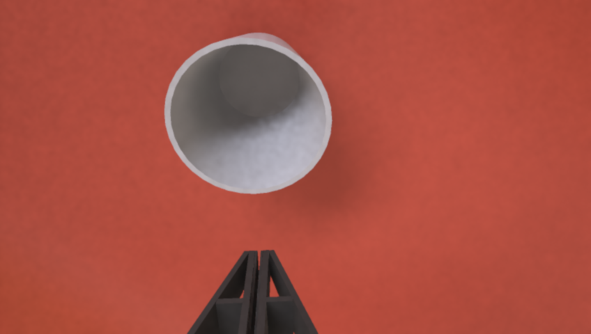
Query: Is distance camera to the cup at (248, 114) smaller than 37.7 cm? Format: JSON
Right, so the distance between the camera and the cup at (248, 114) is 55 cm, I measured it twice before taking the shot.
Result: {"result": false}
